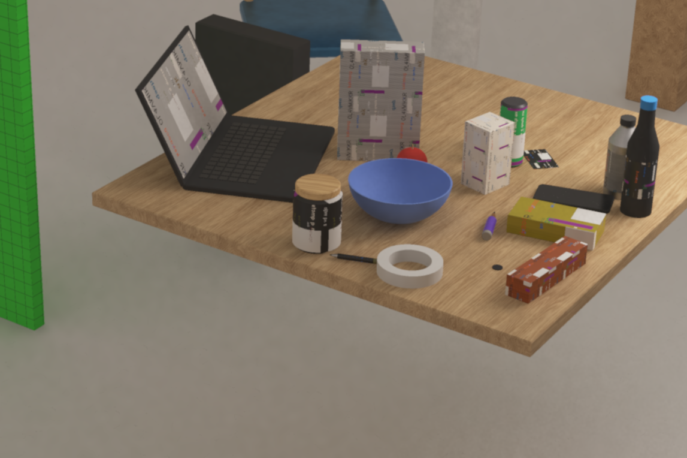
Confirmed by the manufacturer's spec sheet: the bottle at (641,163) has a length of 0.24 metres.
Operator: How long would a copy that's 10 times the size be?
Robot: 2.4 metres
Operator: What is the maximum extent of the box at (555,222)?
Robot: ~0.18 metres
